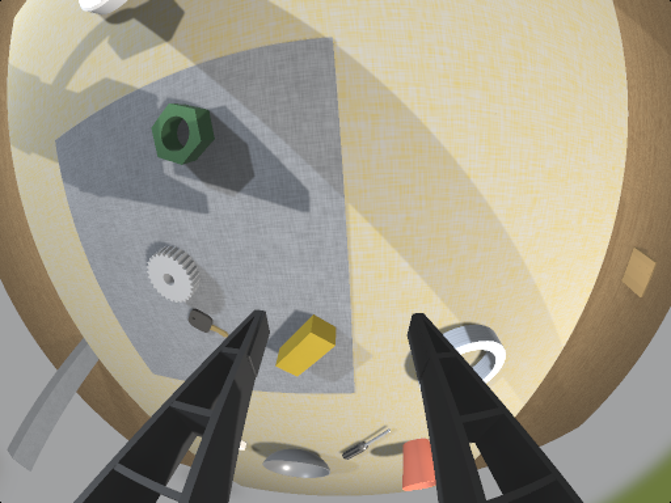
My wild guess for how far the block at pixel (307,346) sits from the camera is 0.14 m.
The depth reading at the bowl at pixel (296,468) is 0.409 m.
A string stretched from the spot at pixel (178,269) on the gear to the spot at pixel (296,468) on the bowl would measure 0.495 m.
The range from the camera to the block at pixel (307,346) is 0.212 m.
